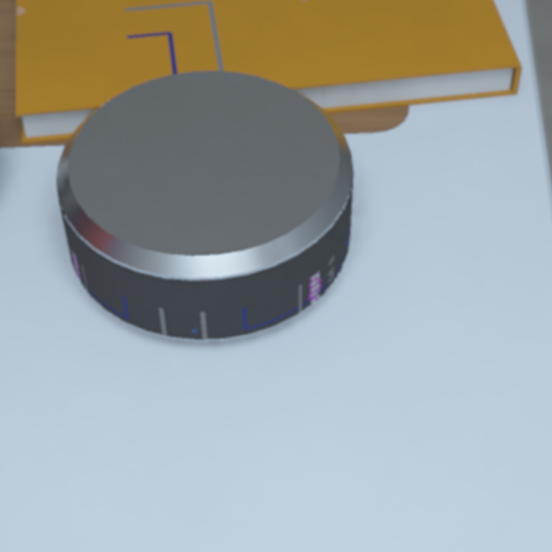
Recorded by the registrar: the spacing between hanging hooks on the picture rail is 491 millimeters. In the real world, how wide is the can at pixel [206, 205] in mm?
81 millimeters
